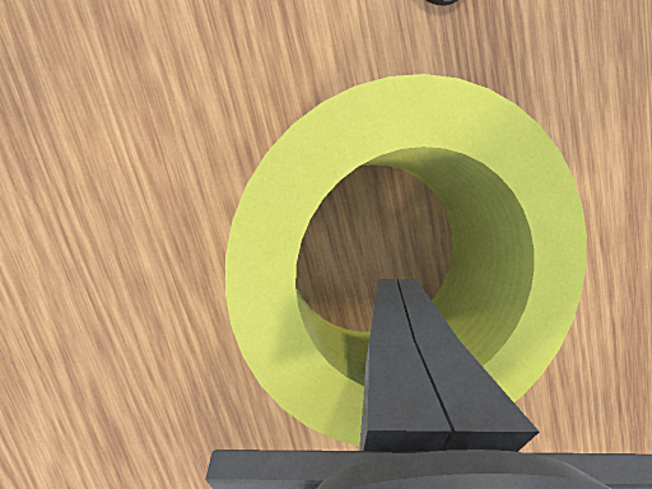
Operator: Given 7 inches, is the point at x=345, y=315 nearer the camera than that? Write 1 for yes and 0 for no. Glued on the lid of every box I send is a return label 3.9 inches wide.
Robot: 1
